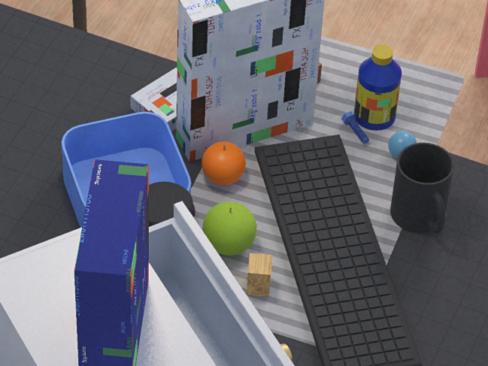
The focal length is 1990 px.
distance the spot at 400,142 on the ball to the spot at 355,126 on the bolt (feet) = 0.3
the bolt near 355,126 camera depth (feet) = 9.7
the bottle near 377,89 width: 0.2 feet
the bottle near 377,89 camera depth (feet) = 9.6
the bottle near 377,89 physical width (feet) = 0.2
